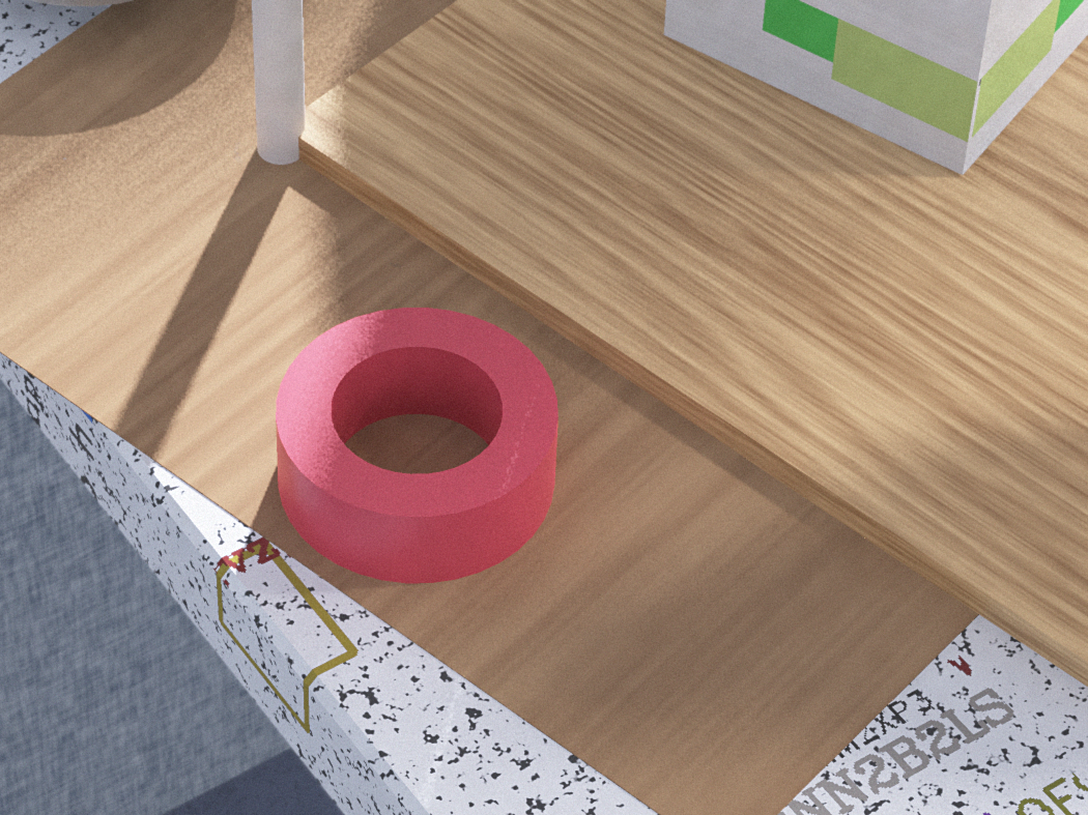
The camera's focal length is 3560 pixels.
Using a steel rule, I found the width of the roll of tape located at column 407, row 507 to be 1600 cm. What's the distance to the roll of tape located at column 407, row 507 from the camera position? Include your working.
1600 cm can't be right, so I'll go by the picture.
True size ≈ 5.1 cm
Edge pixels: (277, 445), (555, 445)
Size in pixels = 555 − 277 = 278 px
Distance from the camera = focal length × true size ÷ size in pixels = 3560 × 5.1 ÷ 278 = 65.3 cm
